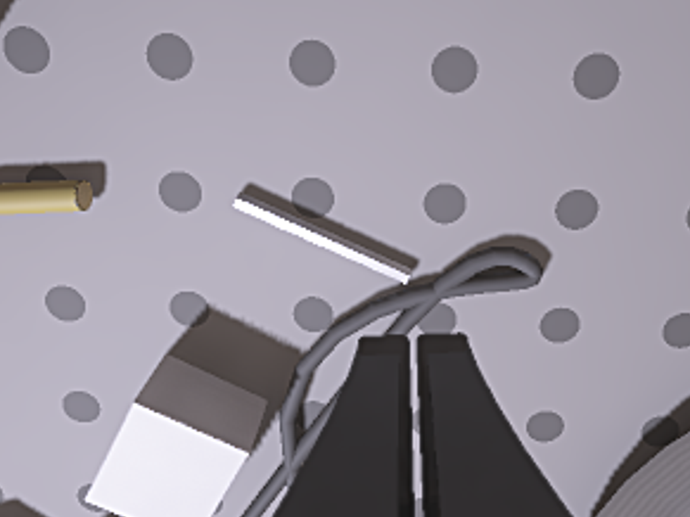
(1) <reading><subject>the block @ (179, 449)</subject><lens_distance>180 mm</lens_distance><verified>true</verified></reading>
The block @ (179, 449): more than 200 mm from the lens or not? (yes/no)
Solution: No.
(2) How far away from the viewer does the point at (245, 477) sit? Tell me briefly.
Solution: Depth: 213 mm.
